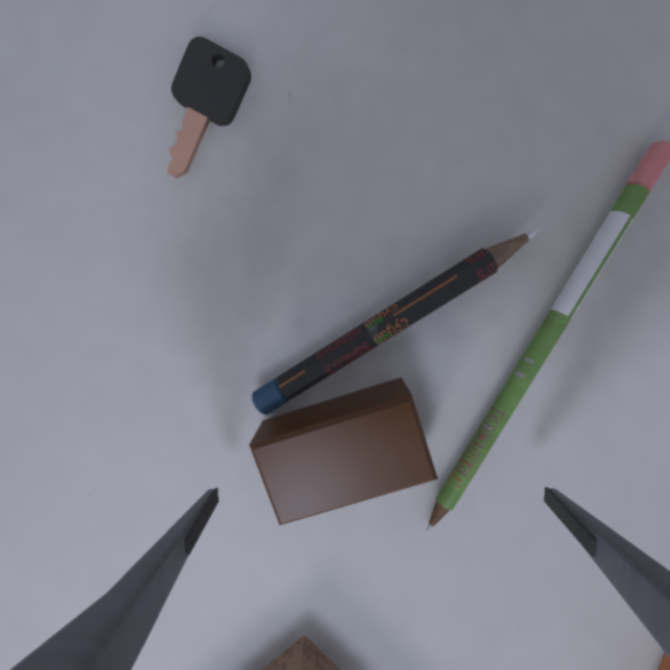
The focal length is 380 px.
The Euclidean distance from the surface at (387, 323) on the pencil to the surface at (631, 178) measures 0.09 metres.
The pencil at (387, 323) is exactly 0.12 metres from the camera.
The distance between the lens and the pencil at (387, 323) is 0.12 metres.
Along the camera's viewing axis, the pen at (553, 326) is 0.12 metres out.
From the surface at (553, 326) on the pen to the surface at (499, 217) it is 0.04 metres.
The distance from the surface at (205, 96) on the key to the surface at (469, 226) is 0.09 metres.
